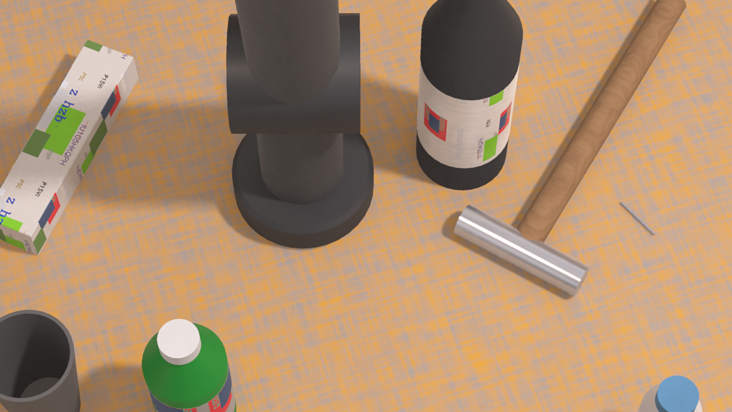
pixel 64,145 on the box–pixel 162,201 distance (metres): 0.09
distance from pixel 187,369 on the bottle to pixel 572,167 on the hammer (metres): 0.38
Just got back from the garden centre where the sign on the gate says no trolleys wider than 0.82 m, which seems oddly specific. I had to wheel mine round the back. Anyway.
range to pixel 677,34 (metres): 1.55
